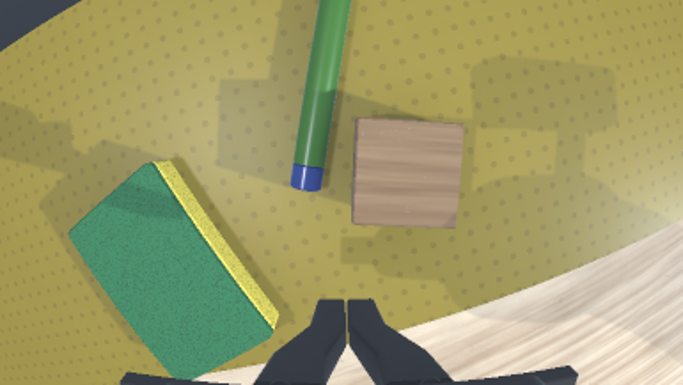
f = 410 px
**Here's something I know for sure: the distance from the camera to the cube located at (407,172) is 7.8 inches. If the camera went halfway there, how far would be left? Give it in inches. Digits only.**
3.9

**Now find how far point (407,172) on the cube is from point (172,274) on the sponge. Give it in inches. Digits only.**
5.9

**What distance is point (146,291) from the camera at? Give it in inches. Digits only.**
9.2

